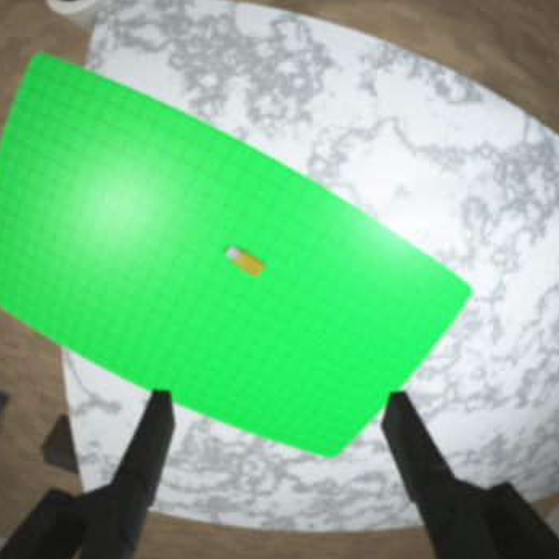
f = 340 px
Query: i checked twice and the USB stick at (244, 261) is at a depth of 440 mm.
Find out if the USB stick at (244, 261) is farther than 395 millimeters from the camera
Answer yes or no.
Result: Yes
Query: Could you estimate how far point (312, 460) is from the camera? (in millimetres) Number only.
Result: 610
